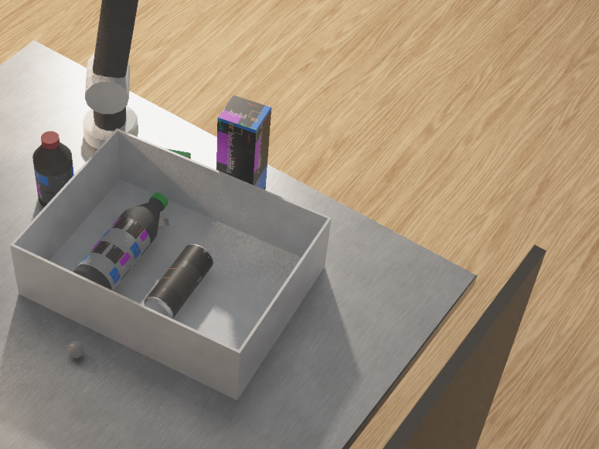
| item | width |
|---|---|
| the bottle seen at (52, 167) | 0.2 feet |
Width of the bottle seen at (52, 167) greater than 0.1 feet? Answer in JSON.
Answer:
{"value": true}
